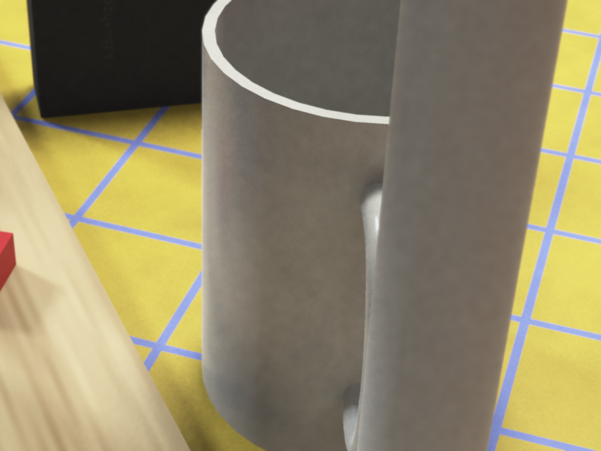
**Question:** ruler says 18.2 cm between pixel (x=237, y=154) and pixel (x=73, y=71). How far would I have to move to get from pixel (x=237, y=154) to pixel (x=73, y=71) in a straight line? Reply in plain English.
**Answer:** It comes to 18.2 cm.

